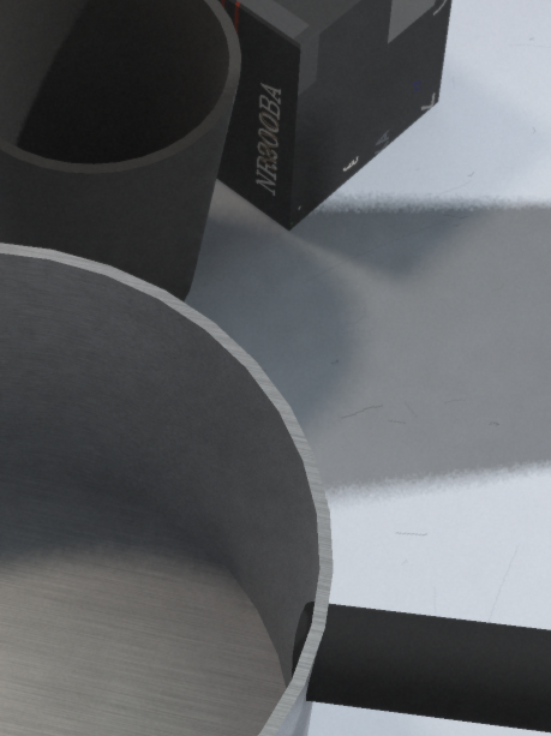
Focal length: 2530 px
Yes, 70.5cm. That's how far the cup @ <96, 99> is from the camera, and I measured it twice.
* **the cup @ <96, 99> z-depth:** 70.5cm.
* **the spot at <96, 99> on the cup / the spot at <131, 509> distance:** 11.8cm.
